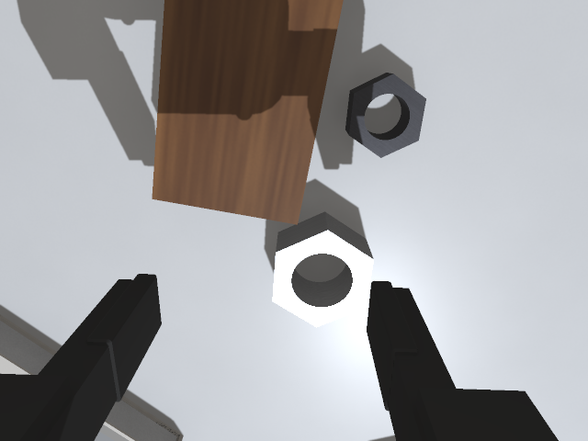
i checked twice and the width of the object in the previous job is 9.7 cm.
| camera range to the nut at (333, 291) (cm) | 17.9 |
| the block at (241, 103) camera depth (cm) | 12.4 |
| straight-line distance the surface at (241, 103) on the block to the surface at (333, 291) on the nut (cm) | 9.2 |
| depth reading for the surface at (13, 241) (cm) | 18.4 |
